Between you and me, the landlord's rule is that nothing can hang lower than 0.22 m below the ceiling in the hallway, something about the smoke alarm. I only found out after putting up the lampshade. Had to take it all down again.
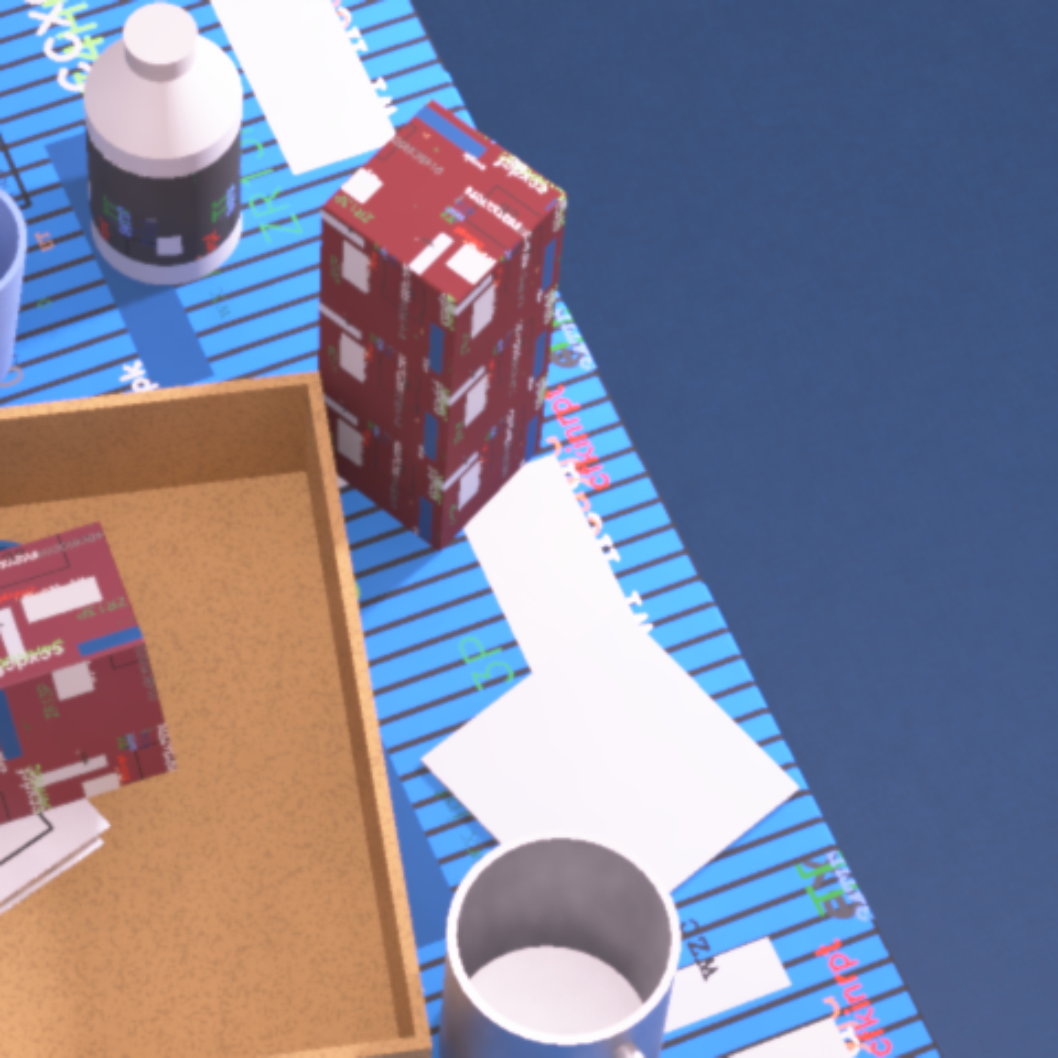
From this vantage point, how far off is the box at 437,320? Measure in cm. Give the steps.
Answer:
Actual size ≈ 9.7 cm
Edge pixels: (319, 314), (552, 338)
Size in pixels = √((552 − 319)² + (338 − 314)²) = 234 px
Focal length ≈ 4690 px
Depth = focal length × actual size ÷ size in pixels = 4690 × 9.7 ÷ 234 = 194.4 cm
